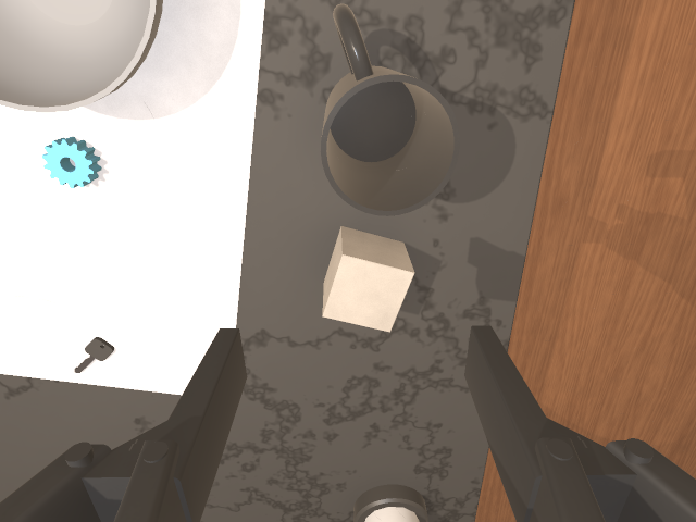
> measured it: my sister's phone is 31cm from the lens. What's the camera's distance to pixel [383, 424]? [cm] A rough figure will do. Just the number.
46
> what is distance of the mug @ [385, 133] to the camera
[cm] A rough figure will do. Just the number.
32
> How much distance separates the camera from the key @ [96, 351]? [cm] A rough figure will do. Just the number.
40
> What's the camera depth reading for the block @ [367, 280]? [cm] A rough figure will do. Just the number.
31
